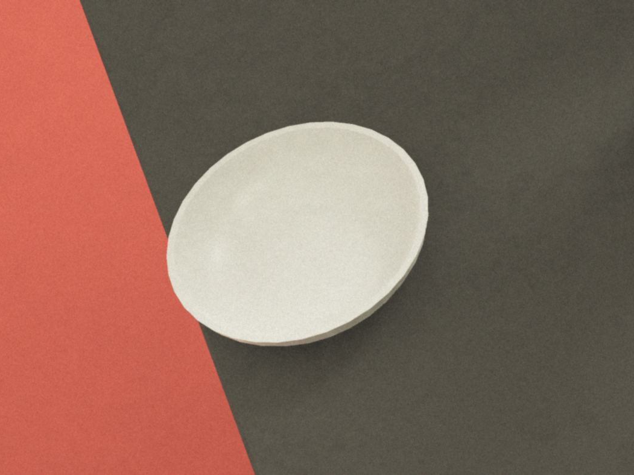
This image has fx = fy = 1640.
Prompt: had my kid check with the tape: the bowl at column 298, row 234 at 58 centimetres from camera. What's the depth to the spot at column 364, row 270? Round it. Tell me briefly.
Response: That's 56 centimetres.

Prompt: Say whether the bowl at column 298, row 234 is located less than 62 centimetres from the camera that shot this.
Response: Yes.

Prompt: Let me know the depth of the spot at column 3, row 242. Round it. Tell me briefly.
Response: The camera is 153 centimetres from the spot at column 3, row 242.

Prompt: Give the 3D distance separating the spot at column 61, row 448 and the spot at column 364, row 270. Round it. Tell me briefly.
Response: 85 centimetres

